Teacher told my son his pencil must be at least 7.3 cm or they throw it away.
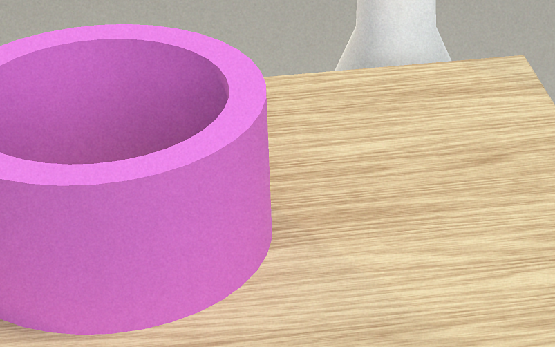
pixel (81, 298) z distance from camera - 38.1 cm
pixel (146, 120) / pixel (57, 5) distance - 309 cm
